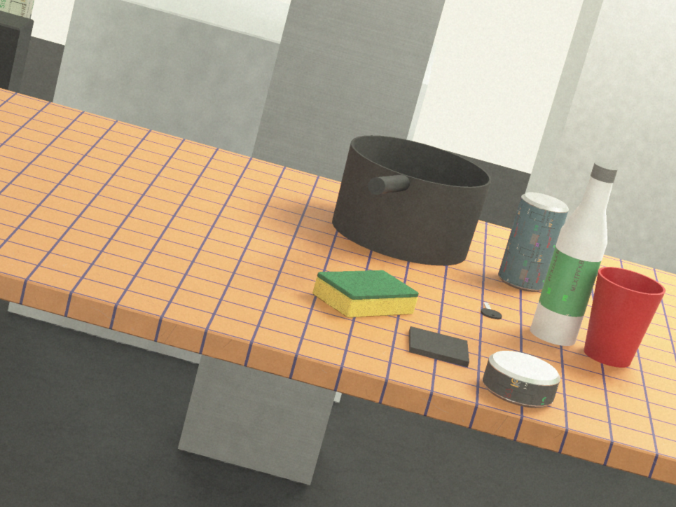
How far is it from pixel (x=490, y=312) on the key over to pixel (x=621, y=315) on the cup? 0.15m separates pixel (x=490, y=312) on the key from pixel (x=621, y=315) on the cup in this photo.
0.15m
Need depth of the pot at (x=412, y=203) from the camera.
2.04m
